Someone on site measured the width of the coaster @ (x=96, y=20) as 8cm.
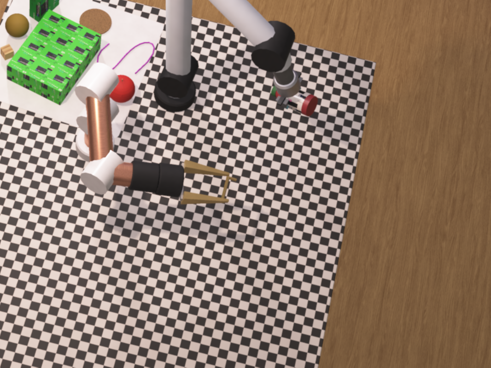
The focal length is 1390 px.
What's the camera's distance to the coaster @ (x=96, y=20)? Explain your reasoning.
Physical size = 8.0 cm, as given
Opposite edges: (83, 13), (110, 26)
Size in the image = sqrt((110 - 83)^2 + (26 - 13)^2) = 30 px
Depth = focal length * physical size / size in the image = 1390 * 8.0 / 30 = 370.7 cm
